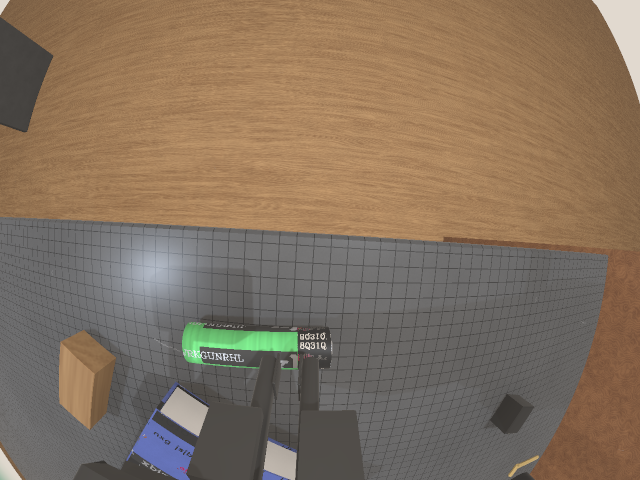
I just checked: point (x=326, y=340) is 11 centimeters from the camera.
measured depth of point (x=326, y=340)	11 centimeters.
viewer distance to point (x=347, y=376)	13 centimeters.
